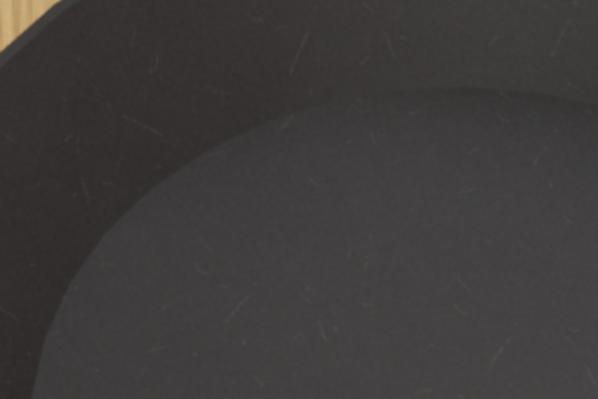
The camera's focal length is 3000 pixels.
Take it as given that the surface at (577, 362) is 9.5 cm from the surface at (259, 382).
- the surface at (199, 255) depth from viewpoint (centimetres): 92.5
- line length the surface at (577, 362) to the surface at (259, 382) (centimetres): 9.5
